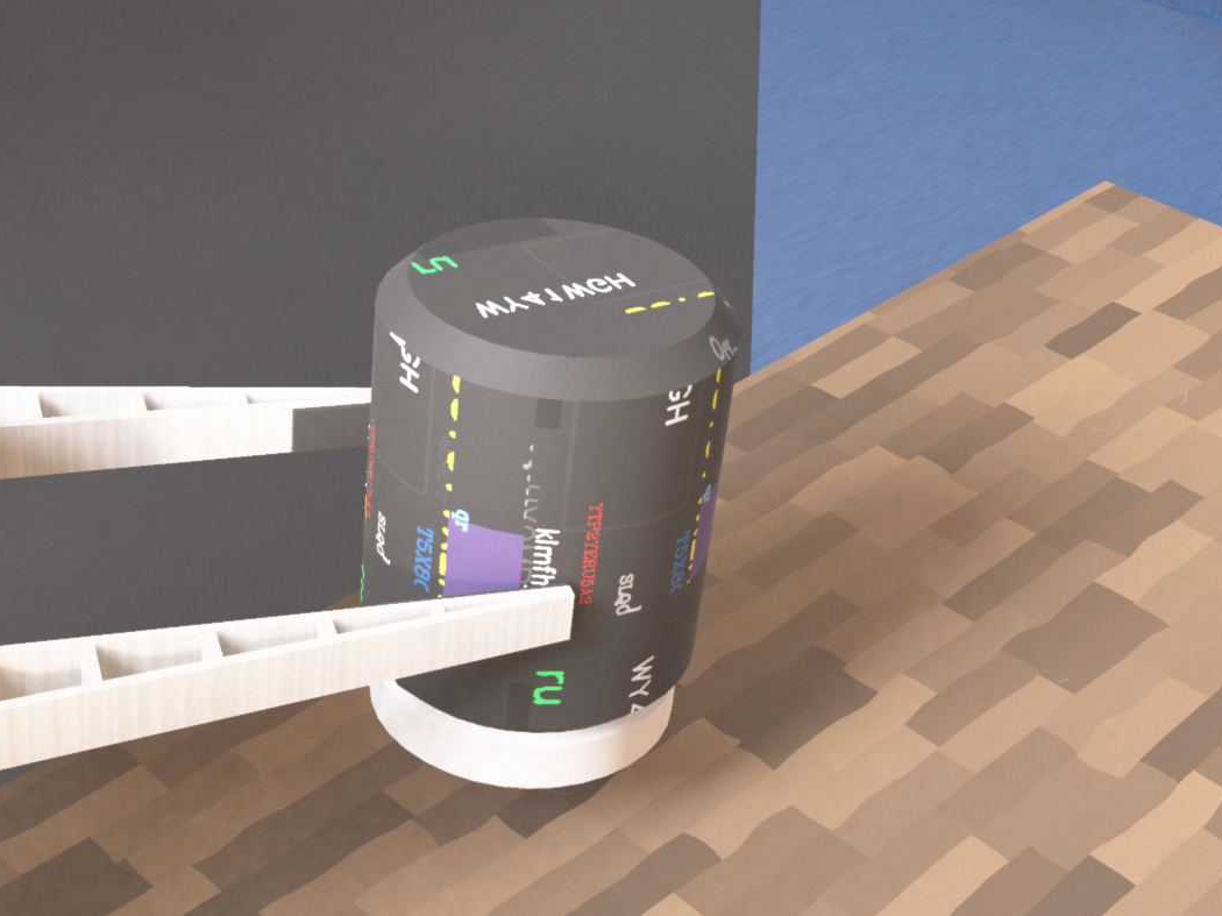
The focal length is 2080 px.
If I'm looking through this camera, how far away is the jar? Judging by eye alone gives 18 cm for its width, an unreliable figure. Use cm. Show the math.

Physical size ≈ 7.1 cm
Edges: (366, 477), (711, 530)
Size in the image = √((711 − 366)² + (530 − 477)²) = 349 px
Depth = focal length × physical size / size in the image = 2080 × 7.1 / 349 = 42.3 cm
